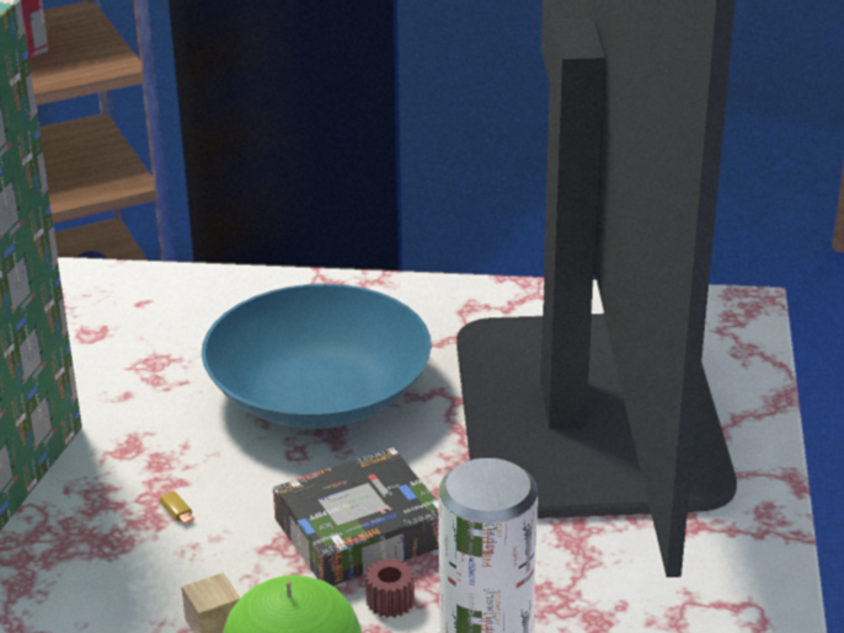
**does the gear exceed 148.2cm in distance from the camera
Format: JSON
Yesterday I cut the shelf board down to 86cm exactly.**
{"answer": false}

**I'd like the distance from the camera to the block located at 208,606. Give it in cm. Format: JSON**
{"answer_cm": 107.5}

